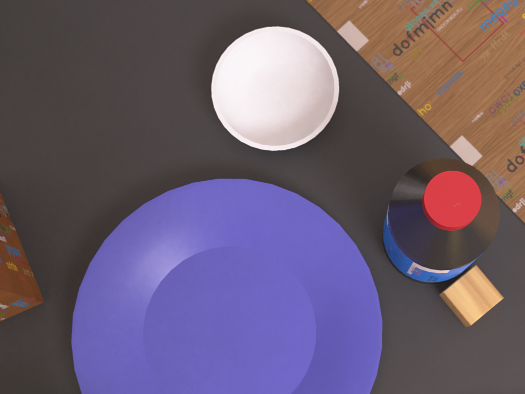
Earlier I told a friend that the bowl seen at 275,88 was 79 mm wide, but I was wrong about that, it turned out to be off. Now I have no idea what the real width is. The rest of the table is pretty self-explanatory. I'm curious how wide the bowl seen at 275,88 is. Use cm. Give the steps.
Distance from the camera ≈ 71.3 cm
Edges: (230, 133), (319, 44)
Size in the image = sqrt((319 - 230)^2 + (133 - 44)^2) = 126 px
Focal length ≈ 1100 px
Physical size = distance from the camera * size in the image / focal length = 71.3 * 126 / 1100 = 8.2 cm
